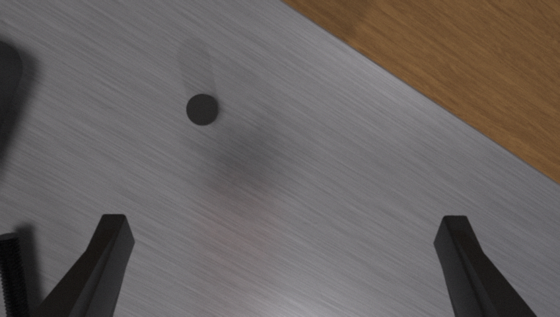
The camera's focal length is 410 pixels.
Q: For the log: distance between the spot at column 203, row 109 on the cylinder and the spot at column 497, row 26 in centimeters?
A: 131
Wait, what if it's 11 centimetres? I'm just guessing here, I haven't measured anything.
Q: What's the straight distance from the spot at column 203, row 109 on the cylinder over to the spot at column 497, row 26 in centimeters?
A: 131
